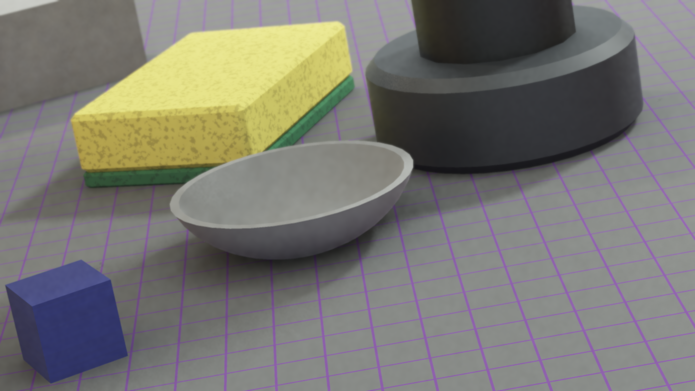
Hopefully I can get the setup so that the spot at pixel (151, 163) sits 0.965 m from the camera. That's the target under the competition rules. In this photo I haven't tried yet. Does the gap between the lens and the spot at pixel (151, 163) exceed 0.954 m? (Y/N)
N
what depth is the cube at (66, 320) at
Roughly 0.552 m
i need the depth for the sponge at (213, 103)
Roughly 0.7 m
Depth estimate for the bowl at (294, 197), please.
Roughly 0.657 m
